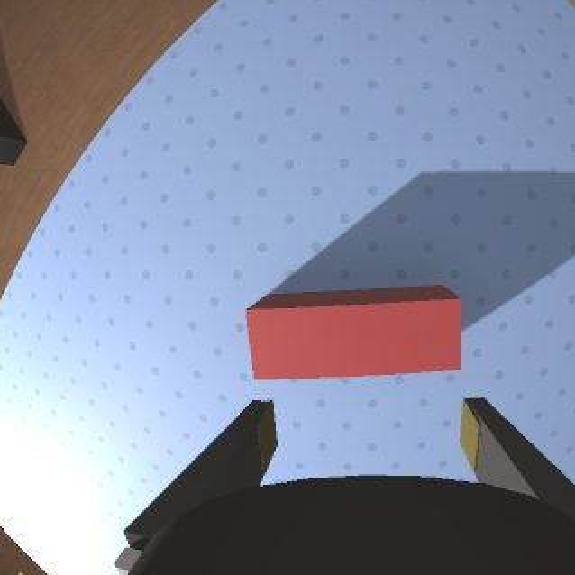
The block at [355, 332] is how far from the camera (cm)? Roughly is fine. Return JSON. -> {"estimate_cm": 18}
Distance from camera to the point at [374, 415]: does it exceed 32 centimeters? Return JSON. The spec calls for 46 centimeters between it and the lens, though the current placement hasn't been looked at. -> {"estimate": false}
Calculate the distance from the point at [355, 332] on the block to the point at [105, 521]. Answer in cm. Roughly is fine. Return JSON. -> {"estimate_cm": 30}
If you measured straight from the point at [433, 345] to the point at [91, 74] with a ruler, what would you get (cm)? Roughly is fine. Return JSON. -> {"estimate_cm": 134}
